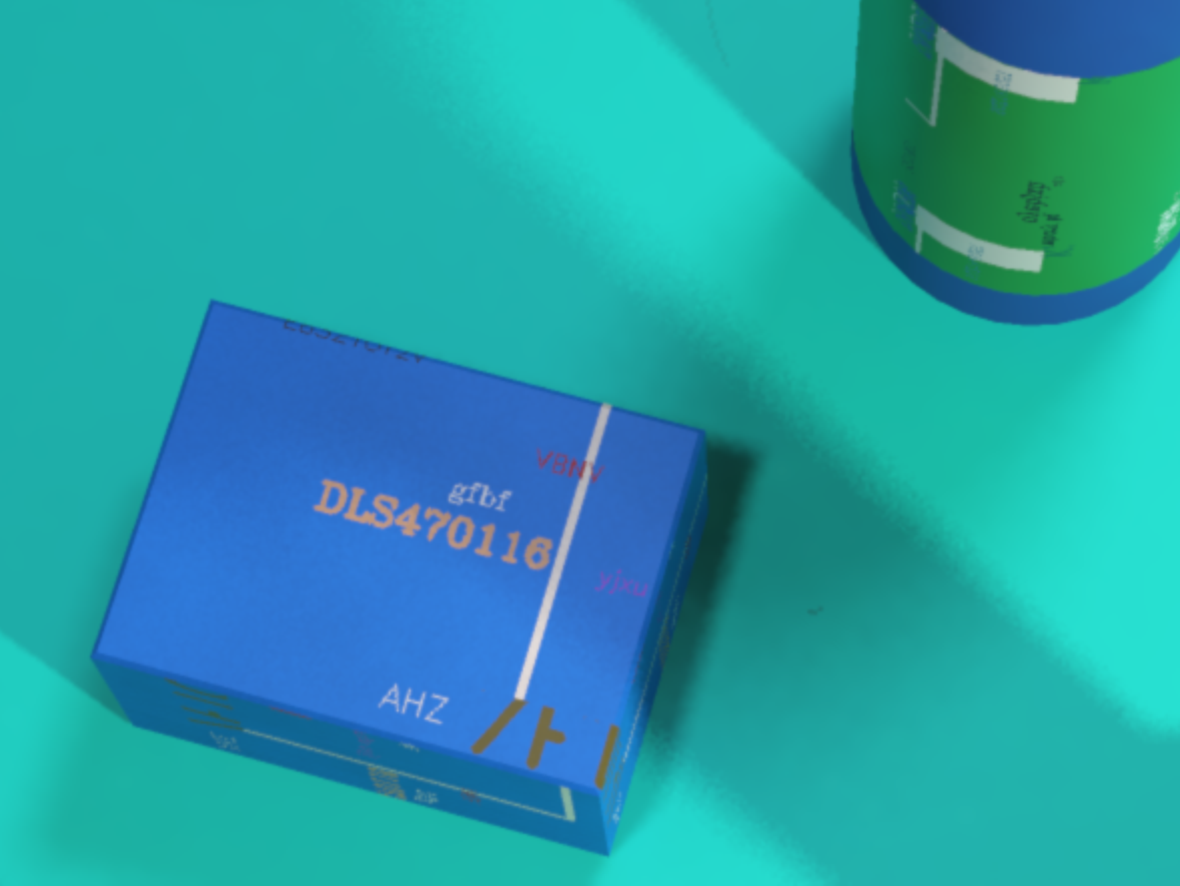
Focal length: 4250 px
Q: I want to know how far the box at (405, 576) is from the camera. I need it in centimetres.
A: 57.4
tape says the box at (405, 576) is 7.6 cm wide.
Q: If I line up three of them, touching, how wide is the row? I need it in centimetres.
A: 22.8
